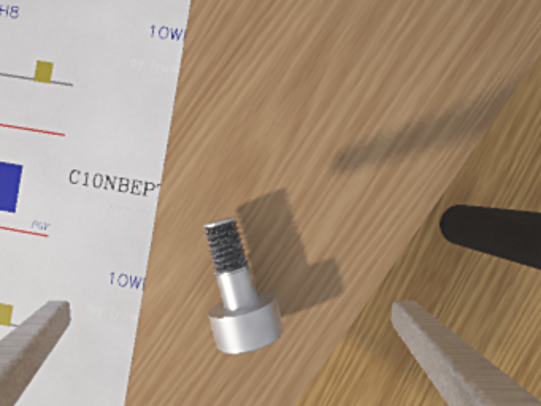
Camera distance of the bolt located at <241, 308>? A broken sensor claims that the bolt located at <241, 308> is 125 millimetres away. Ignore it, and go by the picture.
168 millimetres
